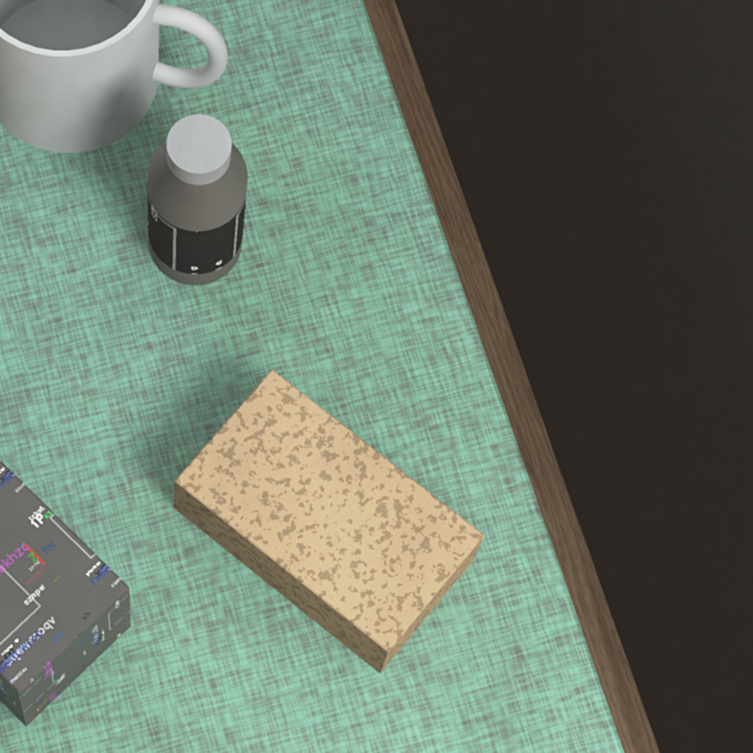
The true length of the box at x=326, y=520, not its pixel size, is 13 cm.
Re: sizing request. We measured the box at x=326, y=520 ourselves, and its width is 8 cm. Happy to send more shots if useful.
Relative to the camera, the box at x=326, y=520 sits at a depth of 119 cm.
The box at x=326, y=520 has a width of 8 cm.
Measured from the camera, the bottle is 119 cm away.
